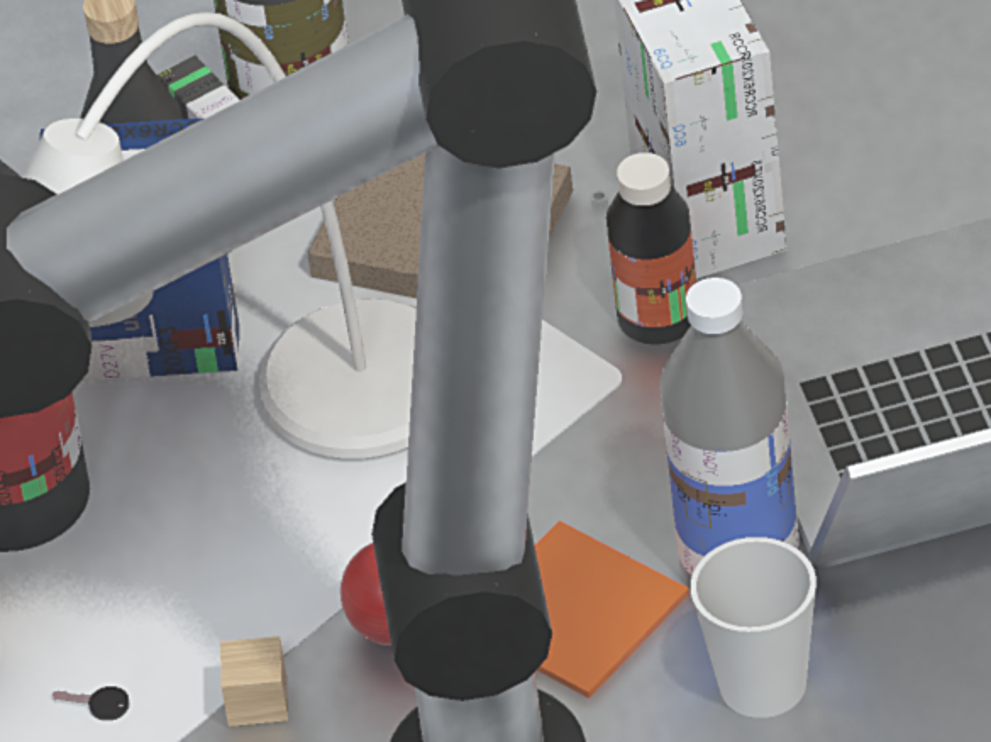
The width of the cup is 0.06 m.
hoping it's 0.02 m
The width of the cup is 0.06 m.
